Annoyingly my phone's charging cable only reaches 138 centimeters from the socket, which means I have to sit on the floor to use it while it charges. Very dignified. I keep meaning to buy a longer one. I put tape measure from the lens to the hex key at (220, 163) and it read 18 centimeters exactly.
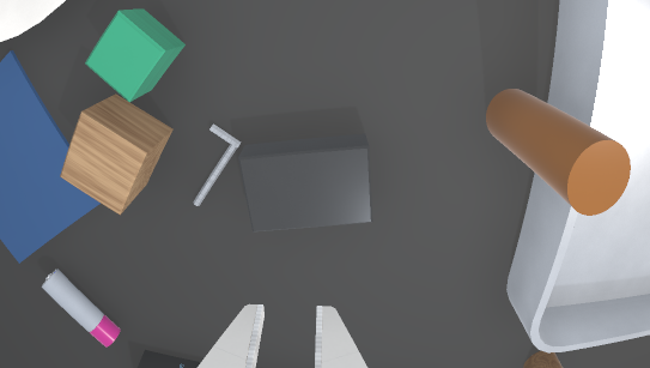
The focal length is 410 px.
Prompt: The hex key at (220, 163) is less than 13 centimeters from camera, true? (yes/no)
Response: no

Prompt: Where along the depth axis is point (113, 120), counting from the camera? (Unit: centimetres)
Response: about 15 centimeters

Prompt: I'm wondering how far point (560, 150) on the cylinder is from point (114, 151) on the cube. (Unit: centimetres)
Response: about 16 centimeters

